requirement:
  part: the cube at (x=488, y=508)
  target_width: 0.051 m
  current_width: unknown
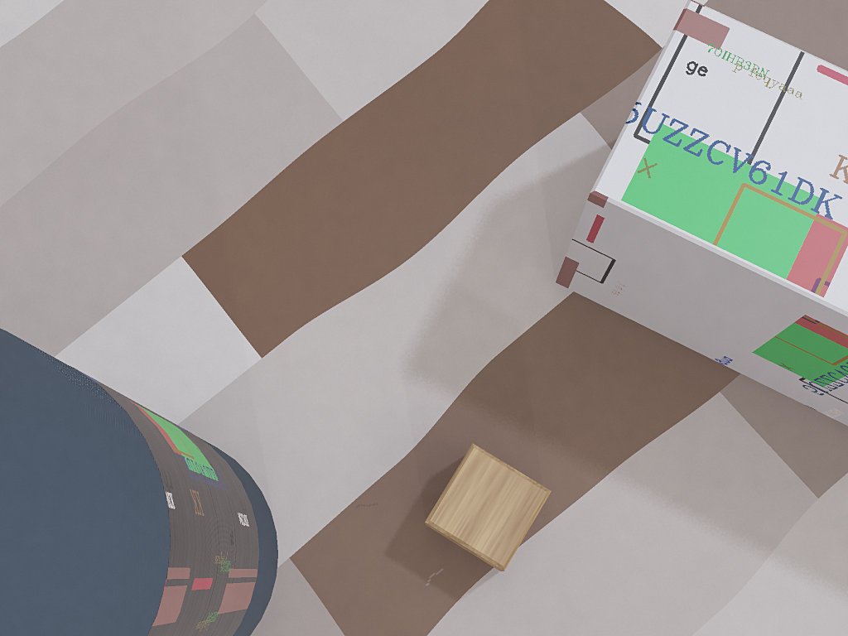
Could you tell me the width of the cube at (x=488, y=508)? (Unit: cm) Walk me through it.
Distance from the camera ≈ 34.7 cm
Edges: (448, 484), (527, 531)
Size in the image = √((527 − 448)² + (531 − 484)²) = 92 px
Focal length ≈ 1220 px
Real size = distance from the camera × size in the image / focal length = 34.7 × 92 / 1220 = 2.6 cm
